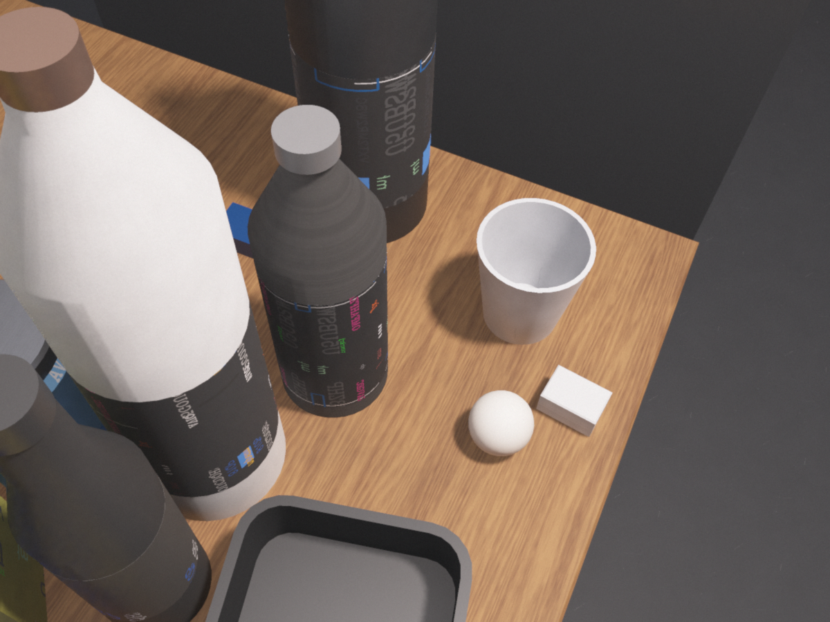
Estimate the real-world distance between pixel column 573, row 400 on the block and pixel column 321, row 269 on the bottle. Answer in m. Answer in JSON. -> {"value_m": 0.2}
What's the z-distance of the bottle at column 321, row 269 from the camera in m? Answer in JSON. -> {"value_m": 0.396}
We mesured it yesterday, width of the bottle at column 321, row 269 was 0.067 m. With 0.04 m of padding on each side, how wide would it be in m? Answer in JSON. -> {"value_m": 0.147}
